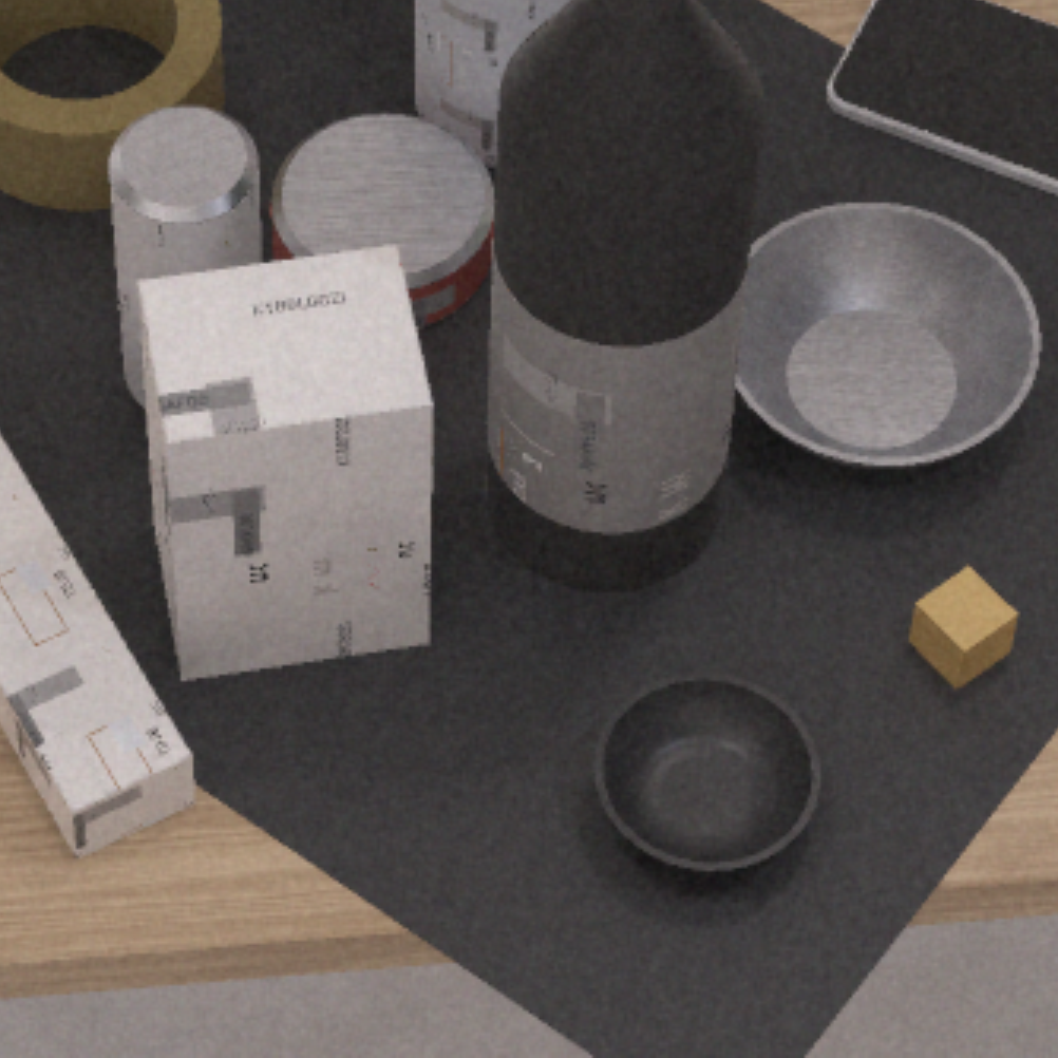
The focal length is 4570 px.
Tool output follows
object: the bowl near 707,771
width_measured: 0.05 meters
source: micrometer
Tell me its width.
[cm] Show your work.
True size = 5.0 cm (your figure)
Answer: 5.0 cm
